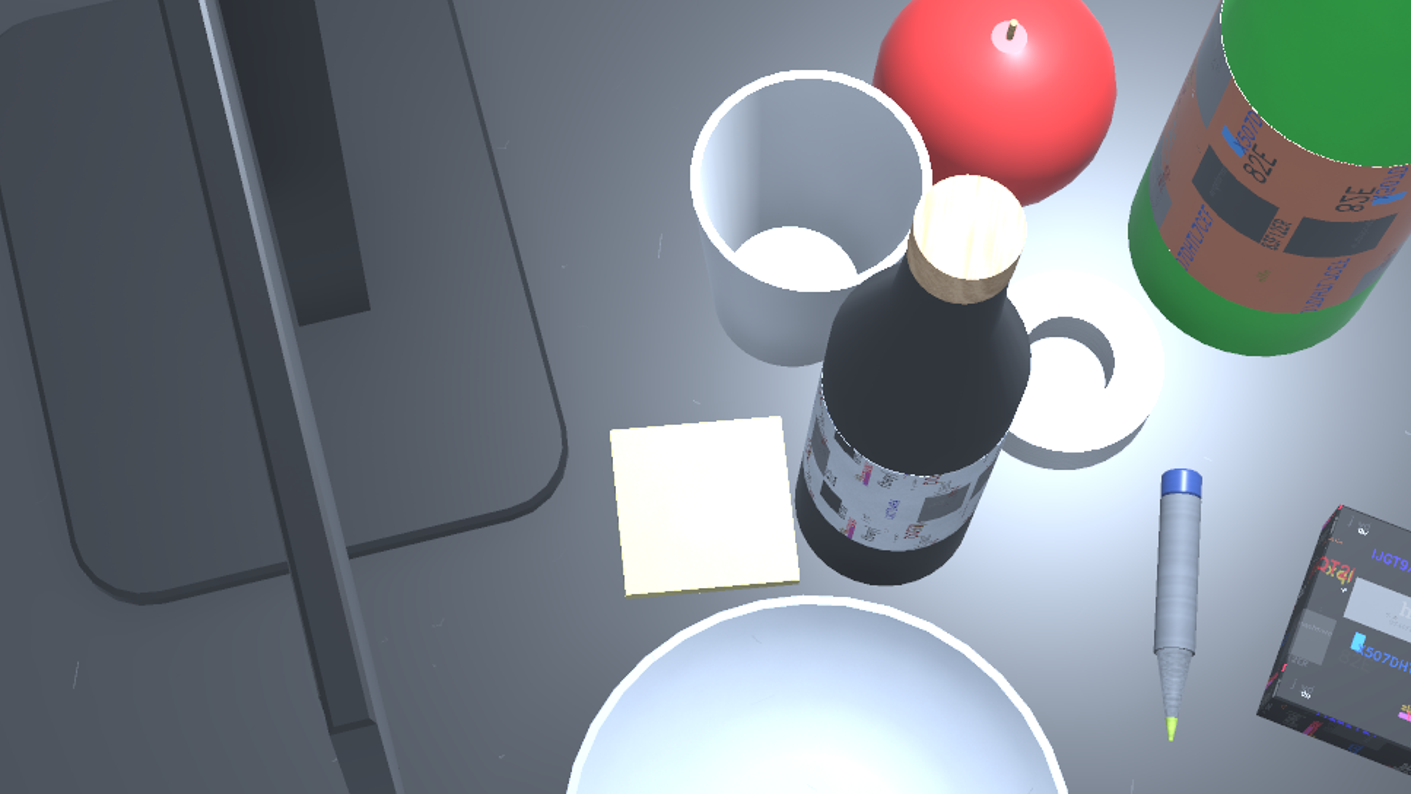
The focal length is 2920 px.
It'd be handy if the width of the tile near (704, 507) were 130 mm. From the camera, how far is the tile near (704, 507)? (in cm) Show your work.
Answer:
Actual size ≈ 5.8 cm
Opposite edges: (618, 514), (789, 500)
Apparent size = √((789 - 618)² + (514 - 500)²) = 172 px
Depth = focal length · actual size / apparent size = 2920 · 5.8 / 172 = 98.5 cm
